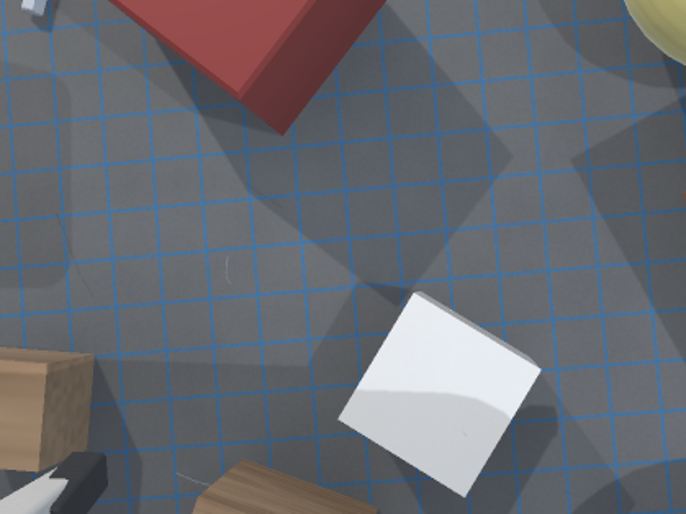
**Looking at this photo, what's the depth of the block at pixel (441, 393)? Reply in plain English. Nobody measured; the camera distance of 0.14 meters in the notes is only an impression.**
Estimated at 0.178 meters.

